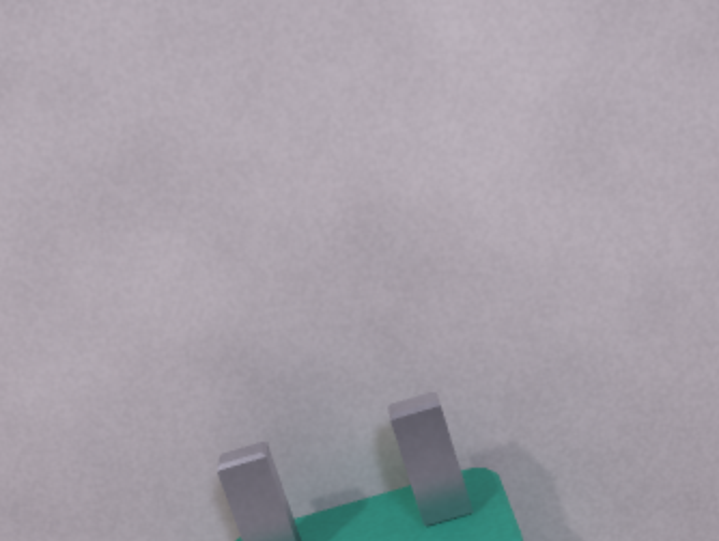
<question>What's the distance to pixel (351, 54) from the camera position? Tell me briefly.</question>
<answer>The camera is 130 mm from pixel (351, 54).</answer>
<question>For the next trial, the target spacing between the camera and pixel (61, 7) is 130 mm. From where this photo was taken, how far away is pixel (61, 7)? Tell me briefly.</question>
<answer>127 mm.</answer>
